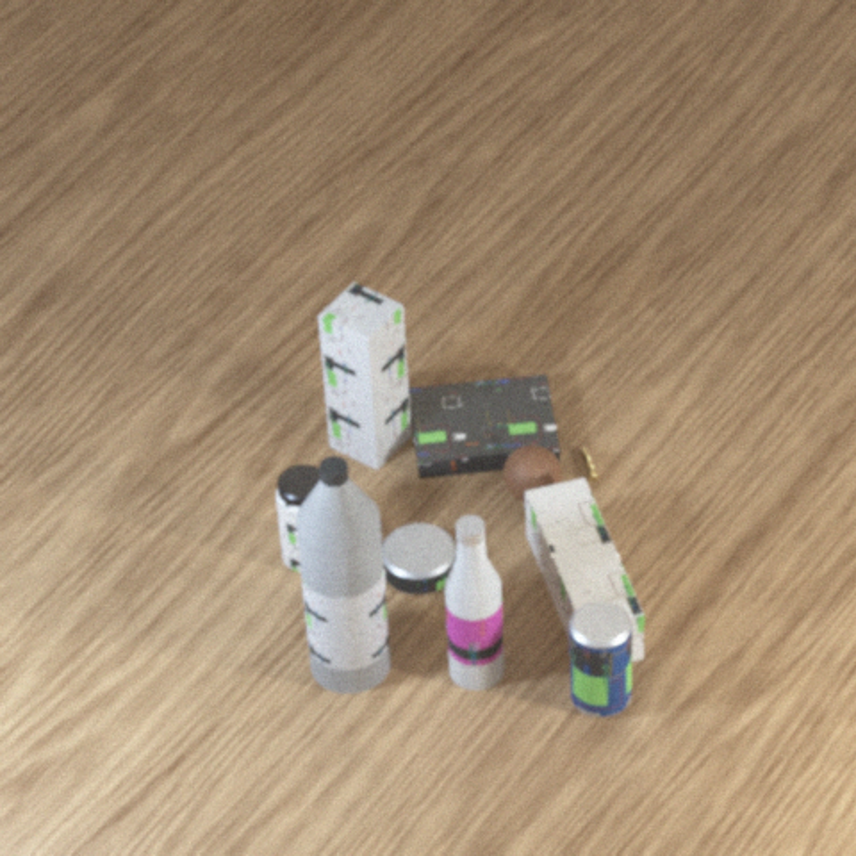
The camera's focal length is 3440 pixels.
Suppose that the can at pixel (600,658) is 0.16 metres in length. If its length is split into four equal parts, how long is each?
0.04 metres
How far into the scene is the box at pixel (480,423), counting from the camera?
About 4.92 metres
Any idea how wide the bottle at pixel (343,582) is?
About 0.1 metres
